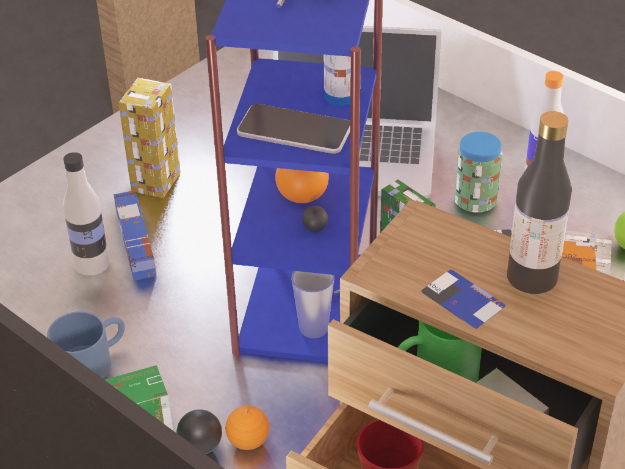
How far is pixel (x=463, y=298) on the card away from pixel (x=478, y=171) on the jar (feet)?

2.4

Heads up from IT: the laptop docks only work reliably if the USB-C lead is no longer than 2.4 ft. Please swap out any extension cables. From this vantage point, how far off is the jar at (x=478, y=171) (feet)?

7.1

